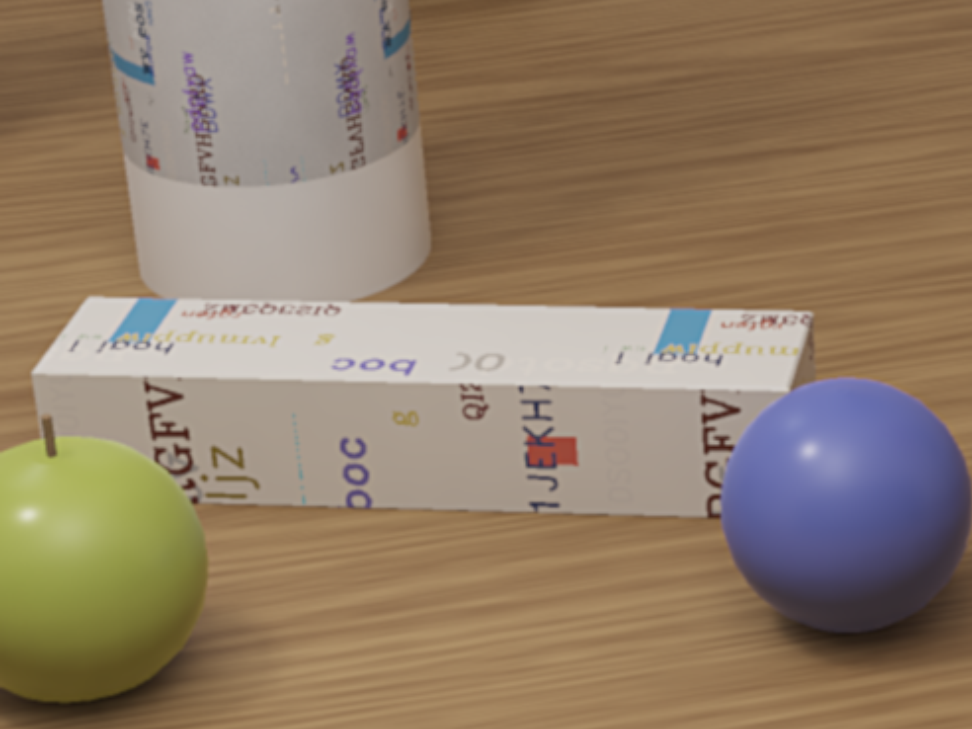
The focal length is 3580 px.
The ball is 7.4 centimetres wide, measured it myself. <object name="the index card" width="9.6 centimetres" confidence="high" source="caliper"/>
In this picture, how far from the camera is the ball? 104.3 centimetres
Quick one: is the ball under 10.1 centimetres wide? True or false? true
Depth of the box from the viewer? 115.3 centimetres
